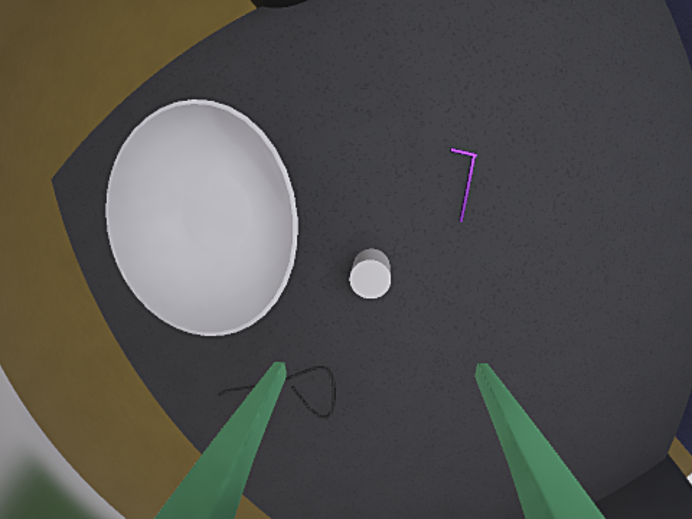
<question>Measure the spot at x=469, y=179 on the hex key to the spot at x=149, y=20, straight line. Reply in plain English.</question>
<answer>Straight line: 1480 mm.</answer>
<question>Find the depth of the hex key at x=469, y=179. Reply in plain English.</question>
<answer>Somewhere near 224 mm.</answer>
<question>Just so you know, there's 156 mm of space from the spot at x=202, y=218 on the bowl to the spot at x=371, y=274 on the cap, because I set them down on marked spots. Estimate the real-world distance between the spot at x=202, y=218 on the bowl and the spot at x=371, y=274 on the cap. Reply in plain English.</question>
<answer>Based on your figure, 156 mm.</answer>
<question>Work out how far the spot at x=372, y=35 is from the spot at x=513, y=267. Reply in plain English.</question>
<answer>228 mm</answer>
